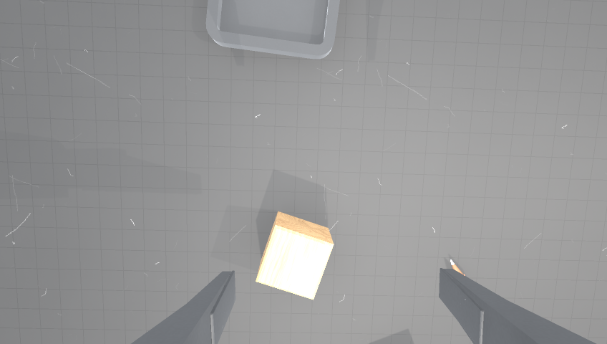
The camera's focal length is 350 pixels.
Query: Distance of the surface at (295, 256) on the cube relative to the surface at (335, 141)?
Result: 8.2 cm.
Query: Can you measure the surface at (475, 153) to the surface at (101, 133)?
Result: 25.7 cm.
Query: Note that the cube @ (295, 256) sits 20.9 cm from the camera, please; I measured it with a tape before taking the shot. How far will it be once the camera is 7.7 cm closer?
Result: 13.2 cm.
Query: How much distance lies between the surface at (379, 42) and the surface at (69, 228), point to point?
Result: 24.9 cm.
